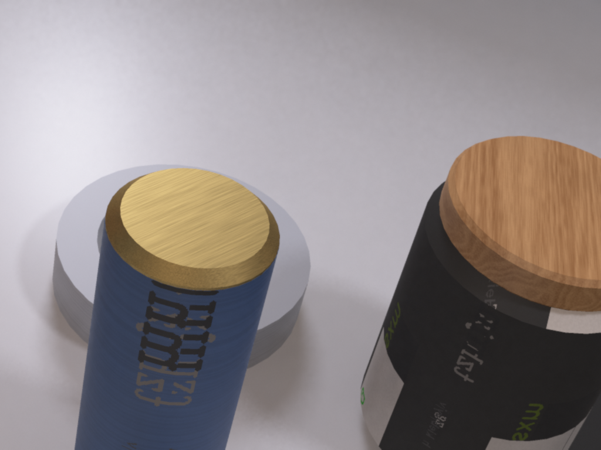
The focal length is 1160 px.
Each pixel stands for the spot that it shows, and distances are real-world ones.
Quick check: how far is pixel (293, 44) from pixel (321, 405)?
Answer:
Roughly 0.274 m in a straight line.
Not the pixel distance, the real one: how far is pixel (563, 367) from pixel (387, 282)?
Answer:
Looks like 0.153 m.
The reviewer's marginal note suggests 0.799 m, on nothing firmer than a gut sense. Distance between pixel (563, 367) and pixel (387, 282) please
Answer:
Around 0.153 m.
